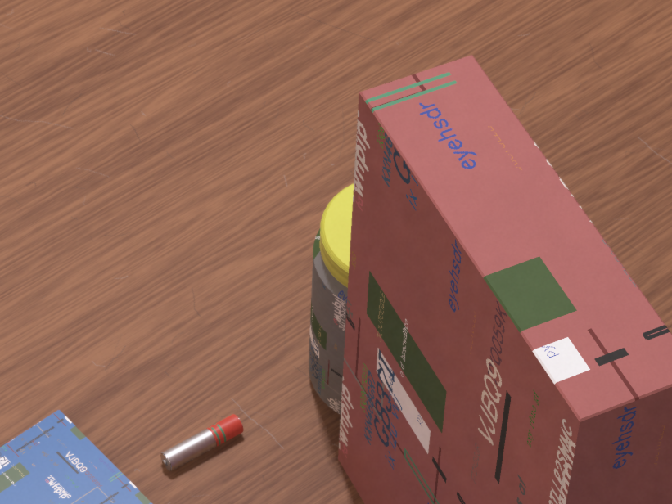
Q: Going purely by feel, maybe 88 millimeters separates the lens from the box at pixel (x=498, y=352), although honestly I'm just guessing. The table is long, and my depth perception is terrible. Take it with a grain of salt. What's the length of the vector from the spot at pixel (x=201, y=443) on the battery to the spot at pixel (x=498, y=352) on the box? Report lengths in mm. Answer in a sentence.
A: The direct distance between the spot at pixel (x=201, y=443) on the battery and the spot at pixel (x=498, y=352) on the box works out to 291 millimeters.
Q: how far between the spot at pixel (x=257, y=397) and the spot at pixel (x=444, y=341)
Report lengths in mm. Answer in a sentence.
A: The 3D distance between the spot at pixel (x=257, y=397) and the spot at pixel (x=444, y=341) comes to 247 millimeters.
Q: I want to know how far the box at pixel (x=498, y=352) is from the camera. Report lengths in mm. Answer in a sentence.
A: The range from the camera to the box at pixel (x=498, y=352) is 1090 millimeters.
